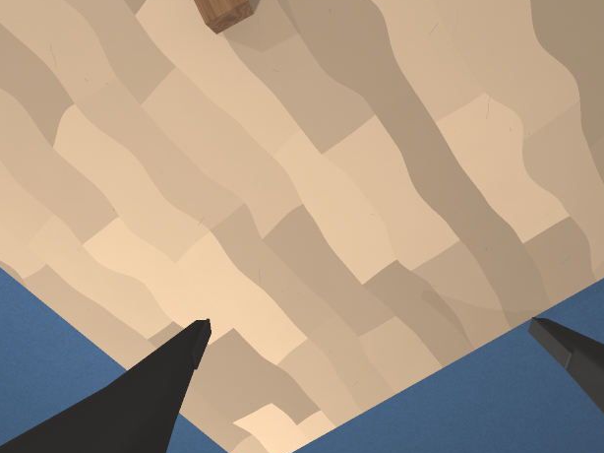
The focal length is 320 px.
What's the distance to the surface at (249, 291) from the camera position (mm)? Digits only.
219
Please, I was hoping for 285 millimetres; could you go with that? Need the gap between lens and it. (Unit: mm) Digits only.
219
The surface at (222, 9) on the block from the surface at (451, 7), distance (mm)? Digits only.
113
